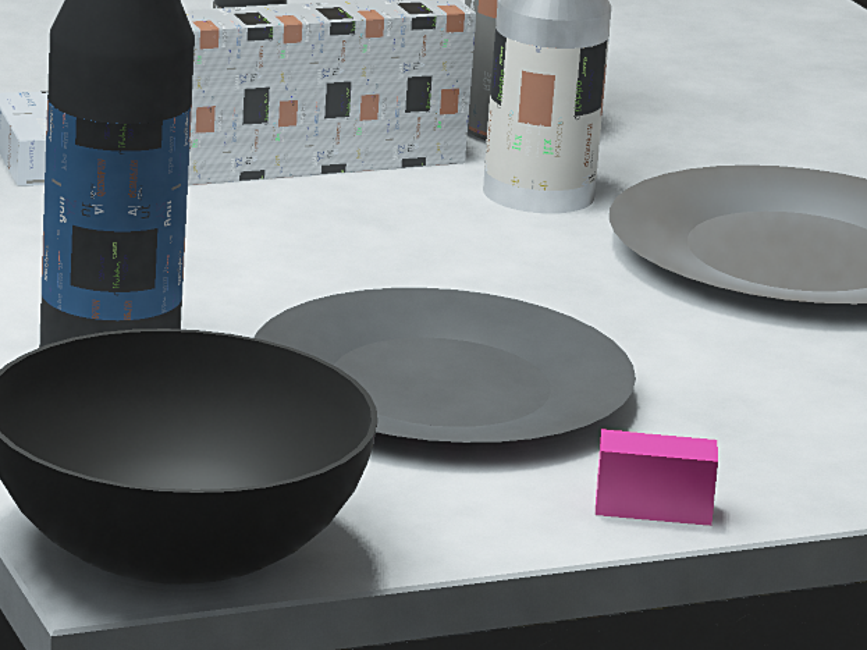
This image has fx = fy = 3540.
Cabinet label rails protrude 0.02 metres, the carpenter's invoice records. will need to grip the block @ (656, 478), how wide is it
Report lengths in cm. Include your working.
Distance ~ 175.5 cm
Endpoints: (597, 472), (715, 482)
Size in pixels = sqrt((715 - 597)**2 + (482 - 472)**2) = 118 px
True size = distance * size in pixels / focal length = 175.5 * 118 / 3540 = 5.8 cm
